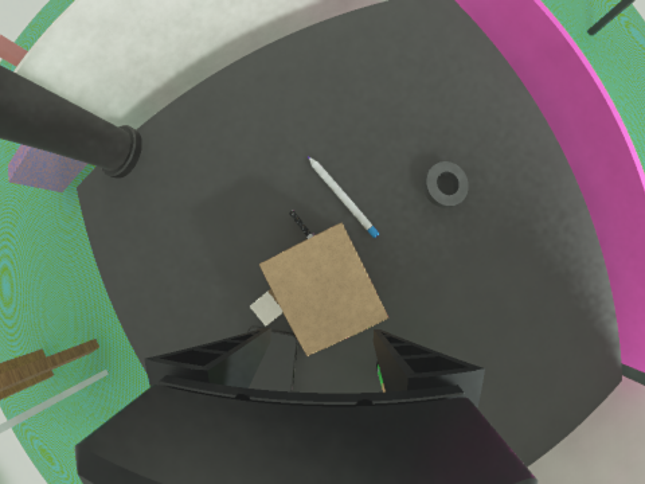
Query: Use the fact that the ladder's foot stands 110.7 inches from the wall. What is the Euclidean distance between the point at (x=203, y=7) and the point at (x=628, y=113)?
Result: 96.7 inches.
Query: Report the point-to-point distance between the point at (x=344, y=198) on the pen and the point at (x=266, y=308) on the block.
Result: 6.6 inches.
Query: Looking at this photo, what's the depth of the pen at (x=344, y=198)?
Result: 13.9 inches.
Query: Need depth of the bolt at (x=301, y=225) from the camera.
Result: 14.1 inches.
